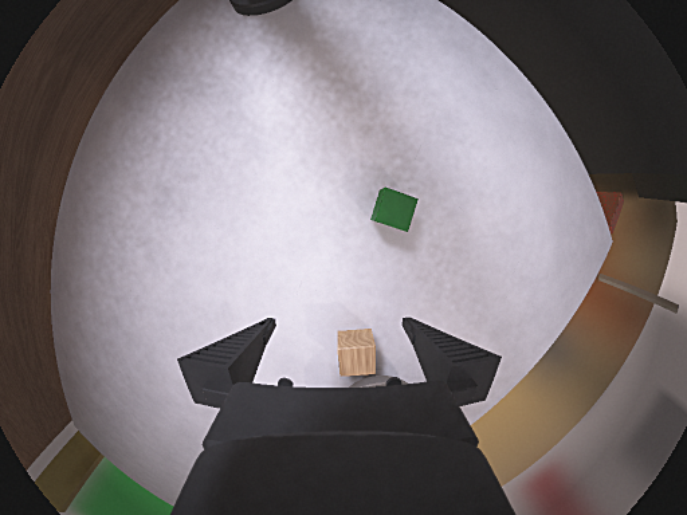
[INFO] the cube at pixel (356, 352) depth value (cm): 21.6
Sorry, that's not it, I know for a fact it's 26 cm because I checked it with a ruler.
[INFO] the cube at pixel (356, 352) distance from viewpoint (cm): 26
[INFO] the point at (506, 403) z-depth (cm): 162.9
